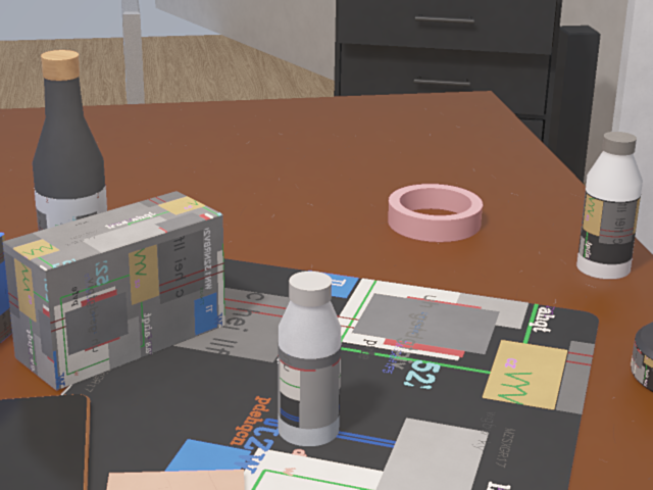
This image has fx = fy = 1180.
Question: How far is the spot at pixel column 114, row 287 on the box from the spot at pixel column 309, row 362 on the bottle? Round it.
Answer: approx. 19cm

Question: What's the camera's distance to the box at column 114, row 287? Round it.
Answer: approx. 94cm

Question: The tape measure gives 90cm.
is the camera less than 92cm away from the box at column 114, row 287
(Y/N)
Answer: Y

